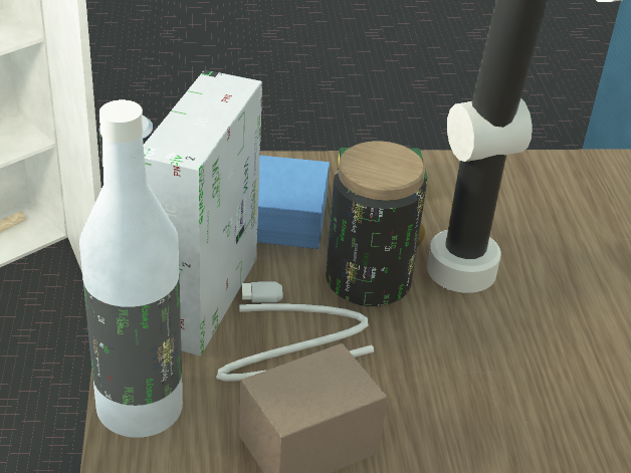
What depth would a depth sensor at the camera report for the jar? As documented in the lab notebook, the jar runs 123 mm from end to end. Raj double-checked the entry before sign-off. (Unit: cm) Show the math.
True span ≈ 12.3 cm (given)
Edges: (369, 306), (383, 142)
Apparent span = sqrt((383 - 369)^2 + (306 - 142)^2) = 165 px
Focal length ≈ 1060 px
Distance = focal length * true span / apparent span = 1060 * 12.3 / 165 = 79.0 cm
